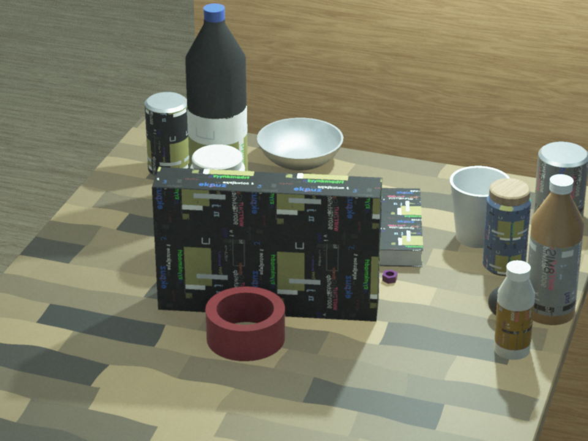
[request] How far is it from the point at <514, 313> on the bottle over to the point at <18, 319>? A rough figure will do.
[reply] Roughly 2 ft.
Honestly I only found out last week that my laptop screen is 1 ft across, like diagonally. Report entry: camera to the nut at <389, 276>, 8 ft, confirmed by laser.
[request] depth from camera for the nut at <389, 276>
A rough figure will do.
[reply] 8 ft.
